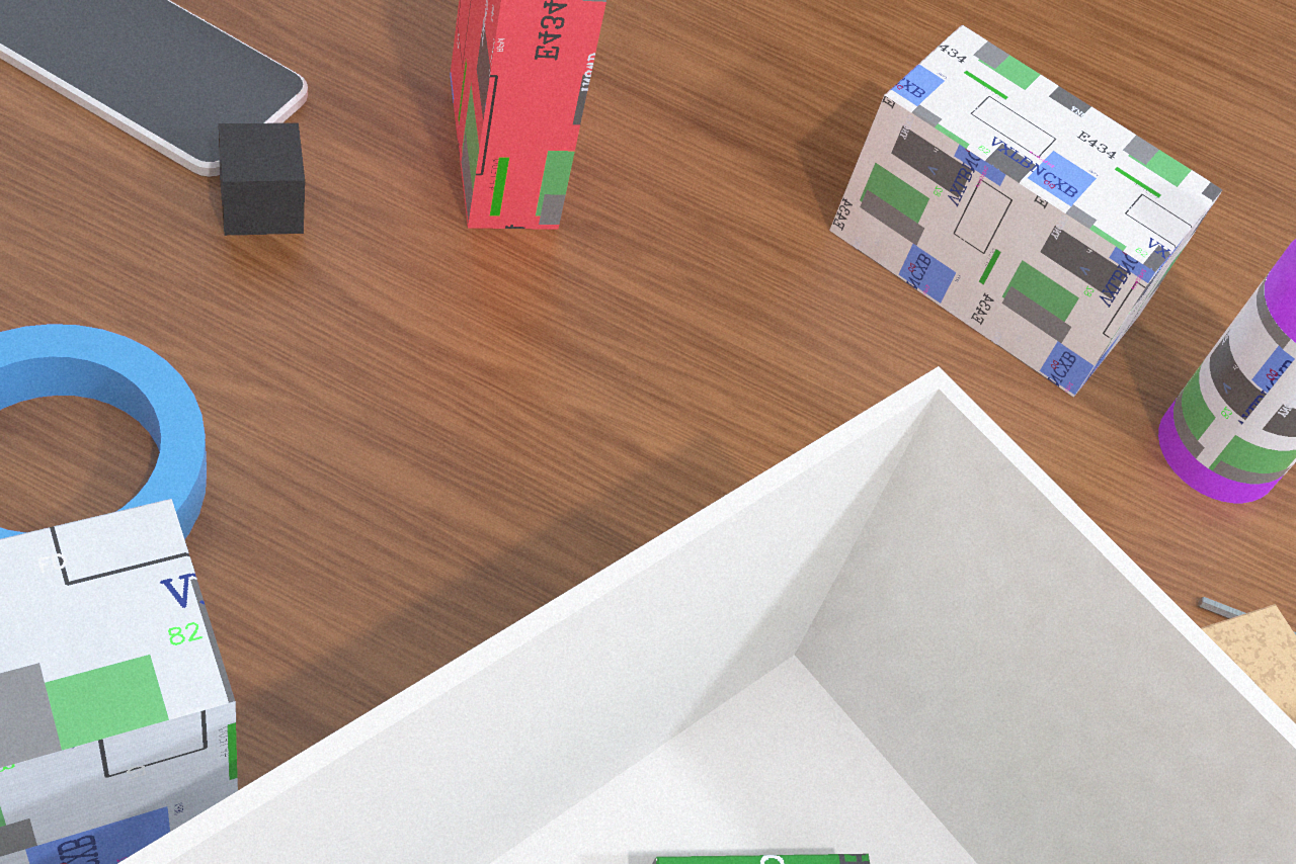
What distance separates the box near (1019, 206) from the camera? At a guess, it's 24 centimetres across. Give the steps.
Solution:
Physical size ≈ 13.5 cm
Opposite edges: (877, 113), (1152, 296)
Size in pixels = √((1152 − 877)² + (296 − 113)²) = 330 px
Focal length ≈ 1690 px
Depth = focal length × physical size / size in pixels = 1690 × 13.5 / 330 = 69.1 cm
